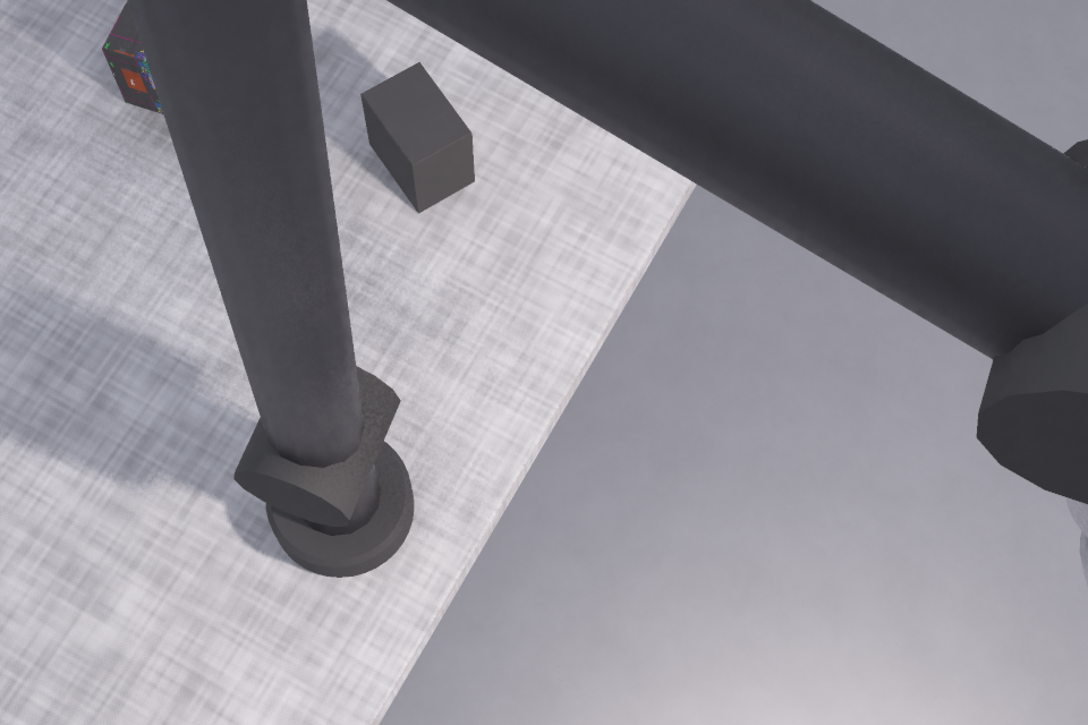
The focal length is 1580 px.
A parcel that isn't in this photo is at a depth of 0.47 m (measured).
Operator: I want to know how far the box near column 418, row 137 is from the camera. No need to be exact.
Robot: Approx. 1.14 m.
